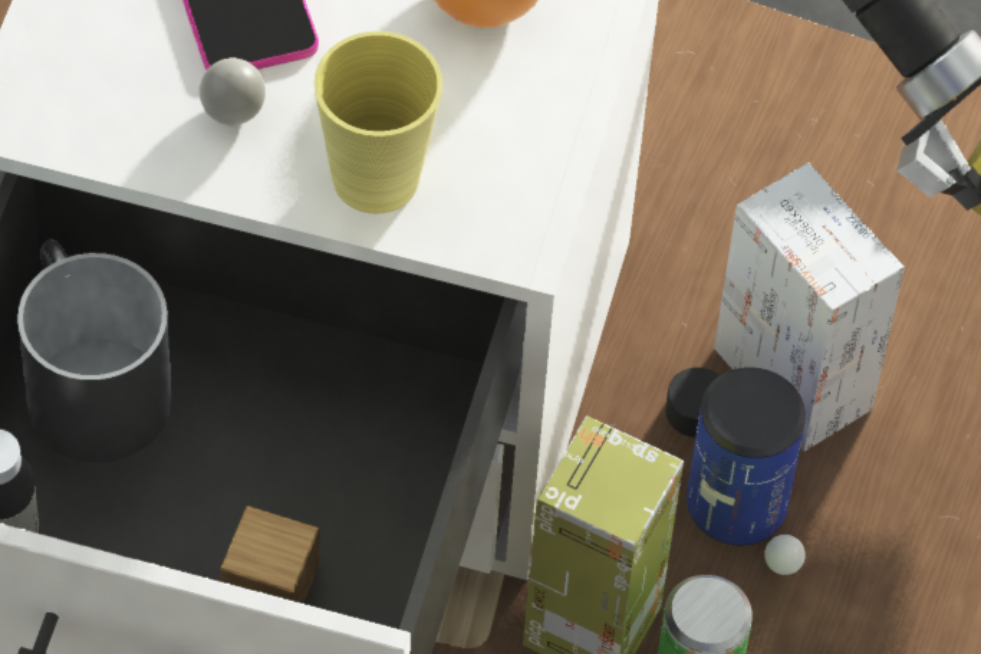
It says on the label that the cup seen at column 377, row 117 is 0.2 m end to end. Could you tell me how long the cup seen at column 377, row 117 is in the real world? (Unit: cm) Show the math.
Actual size ≈ 20.0 cm (as stated)
There's nothing to calculate: the length is 20.0 cm.
